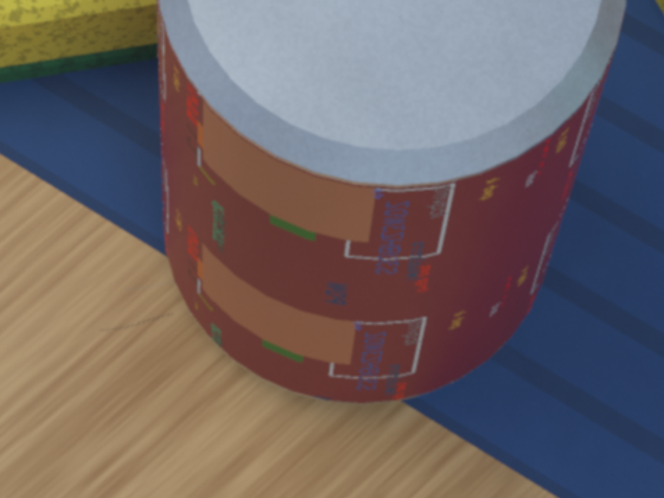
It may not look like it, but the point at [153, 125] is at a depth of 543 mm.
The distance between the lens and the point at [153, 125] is 543 mm.
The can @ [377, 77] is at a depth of 427 mm.
